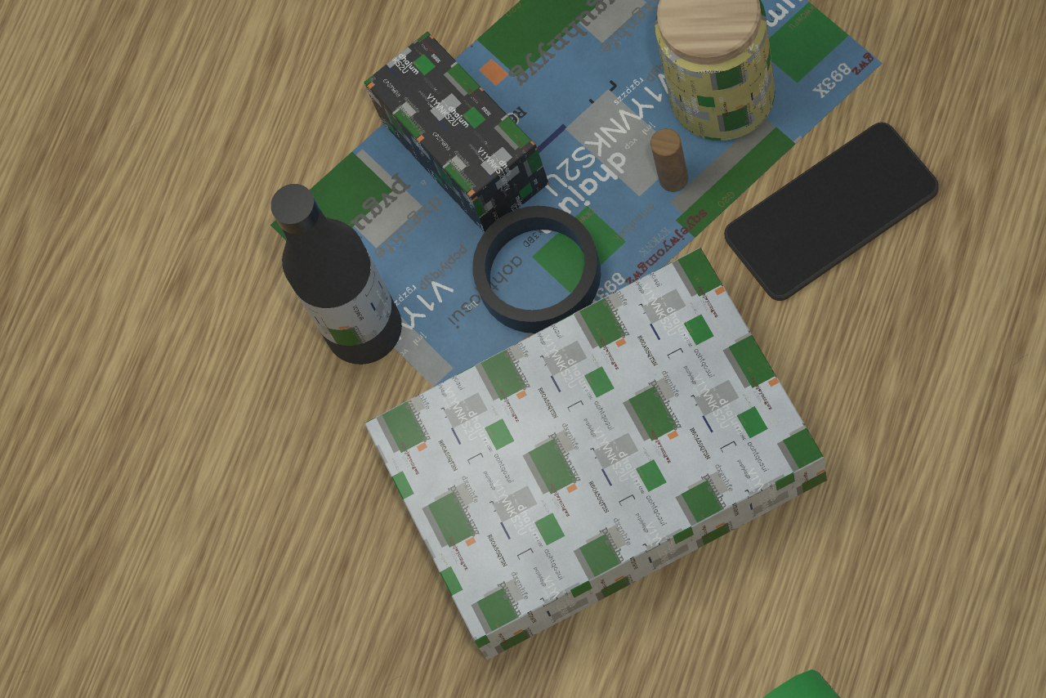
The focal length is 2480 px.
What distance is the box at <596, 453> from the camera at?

1.77m

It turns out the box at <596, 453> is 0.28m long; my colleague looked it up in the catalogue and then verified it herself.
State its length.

0.28m

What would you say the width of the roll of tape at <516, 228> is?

0.09m

